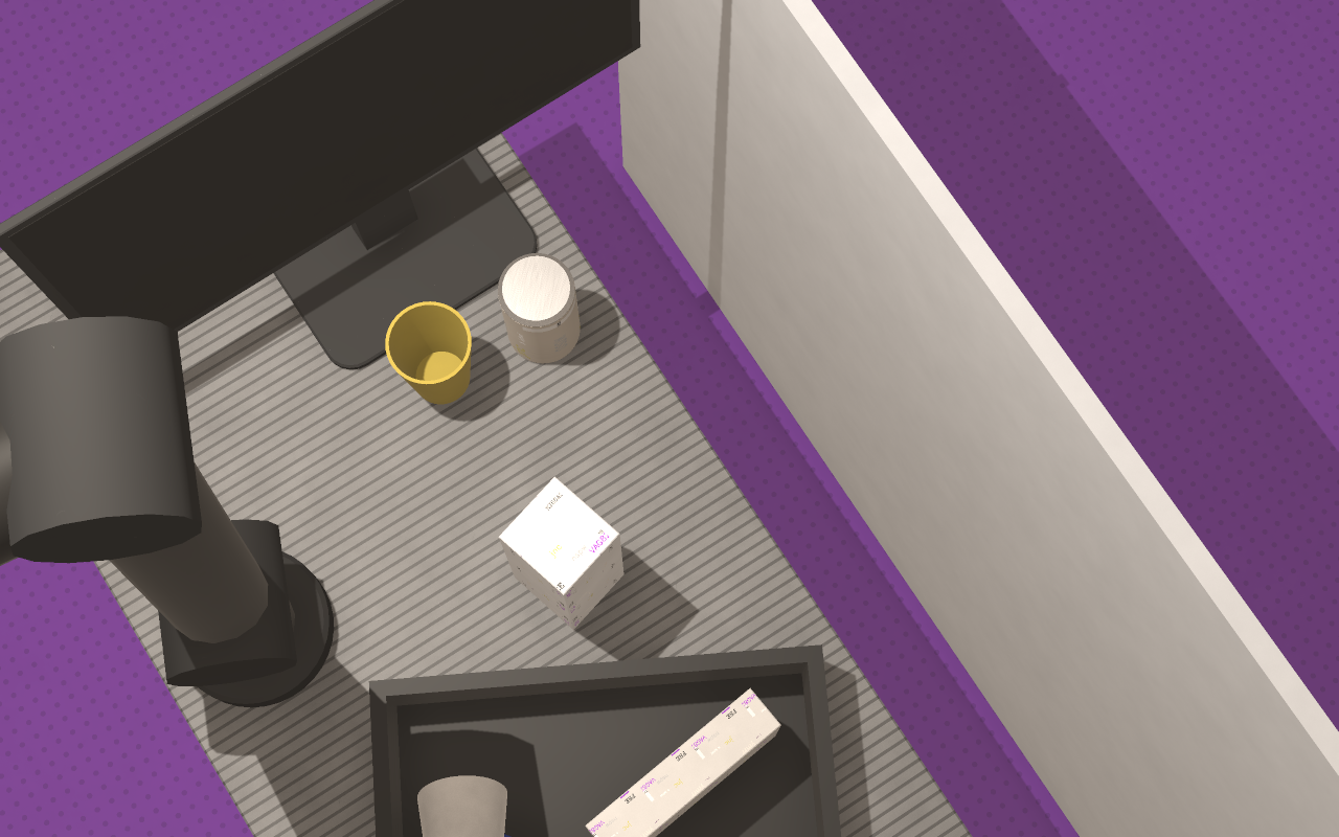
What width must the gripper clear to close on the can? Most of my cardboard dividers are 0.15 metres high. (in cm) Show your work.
Distance from the camera ≈ 173.5 cm
Edge pixels: (502, 313), (577, 303)
Apparent span = √((577 - 502)² + (313 - 303)²) = 76 px
Focal length ≈ 2040 px
Real span = distance from the camera × apparent span / focal length = 173.5 × 76 / 2040 = 6.5 cm
